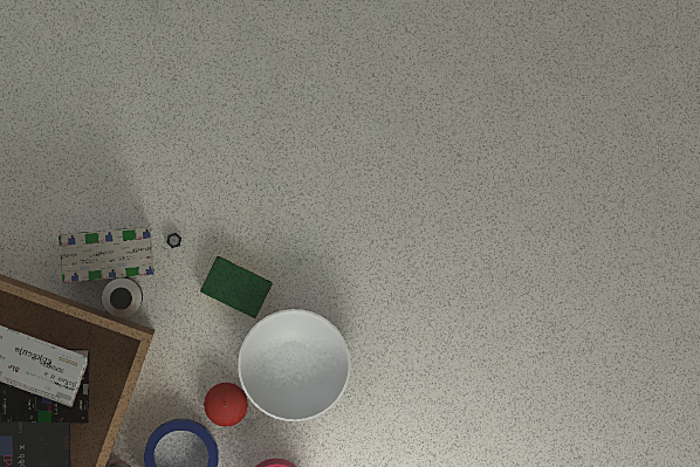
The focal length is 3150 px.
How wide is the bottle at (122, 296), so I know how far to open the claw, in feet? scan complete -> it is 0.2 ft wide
0.2 ft.
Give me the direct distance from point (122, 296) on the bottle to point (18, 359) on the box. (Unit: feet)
Around 0.7 ft.
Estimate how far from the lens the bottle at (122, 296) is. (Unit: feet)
Around 15.8 ft.
